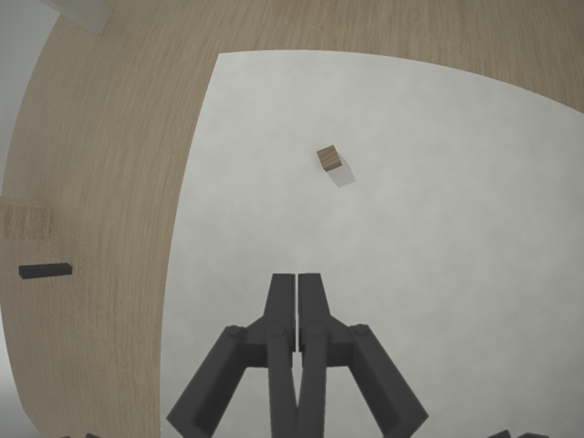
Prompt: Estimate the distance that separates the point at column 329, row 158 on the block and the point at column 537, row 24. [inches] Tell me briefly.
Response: 64.3 in

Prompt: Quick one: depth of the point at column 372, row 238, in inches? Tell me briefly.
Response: Close to 13.1 in.

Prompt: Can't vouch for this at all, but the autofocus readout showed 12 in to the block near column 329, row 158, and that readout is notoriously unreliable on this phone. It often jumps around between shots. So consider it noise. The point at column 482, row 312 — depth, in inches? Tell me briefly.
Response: 11.3 in from the camera.

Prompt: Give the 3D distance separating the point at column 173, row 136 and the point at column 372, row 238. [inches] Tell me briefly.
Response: Roughly 51.4 in.

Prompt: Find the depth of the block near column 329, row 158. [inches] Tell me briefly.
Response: Around 13 in.

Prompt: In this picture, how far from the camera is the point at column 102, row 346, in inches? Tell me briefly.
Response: It's 57.6 in away.

